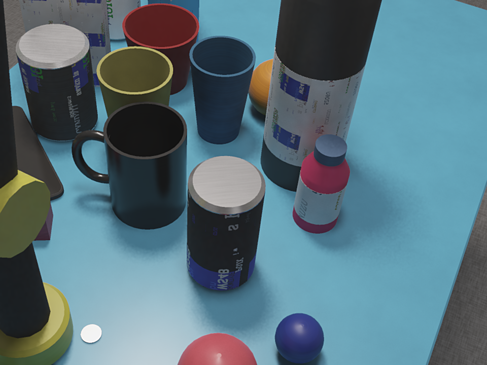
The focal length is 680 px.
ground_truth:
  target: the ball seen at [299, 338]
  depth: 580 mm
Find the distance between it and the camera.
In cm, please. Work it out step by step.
Depth = 58.0 cm (from the question)
So the depth is 58.0 cm.
